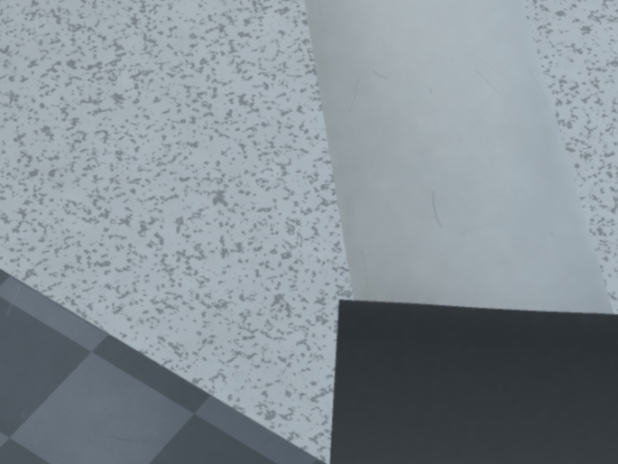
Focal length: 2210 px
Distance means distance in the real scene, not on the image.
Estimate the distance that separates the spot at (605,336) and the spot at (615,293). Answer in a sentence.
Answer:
The vector from the spot at (605,336) to the spot at (615,293) has a length of 118.4 cm.
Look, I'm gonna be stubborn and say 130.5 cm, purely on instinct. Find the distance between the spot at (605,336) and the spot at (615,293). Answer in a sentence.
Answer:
In the real scene, the spot at (605,336) and the spot at (615,293) are separated by 118.4 cm, point to point.
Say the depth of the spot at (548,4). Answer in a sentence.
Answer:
The depth of the spot at (548,4) is 170.1 cm.
